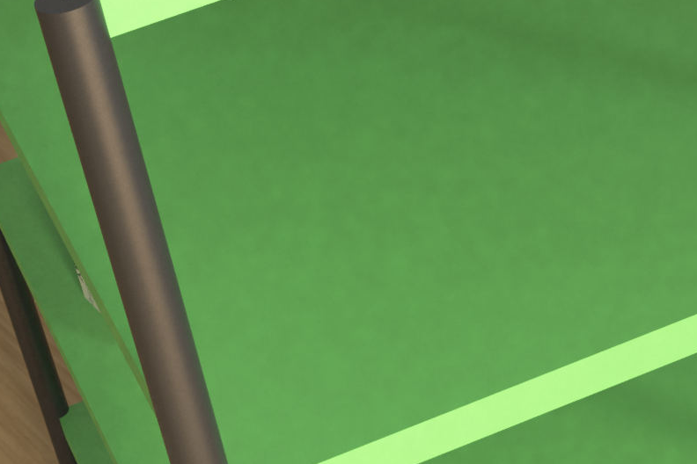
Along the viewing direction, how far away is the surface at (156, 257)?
Around 45.9 centimetres.

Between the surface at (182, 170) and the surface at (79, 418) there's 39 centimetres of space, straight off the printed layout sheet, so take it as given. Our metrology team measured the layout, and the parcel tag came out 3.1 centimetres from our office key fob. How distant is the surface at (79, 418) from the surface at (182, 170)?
It's 39 centimetres, as stated.

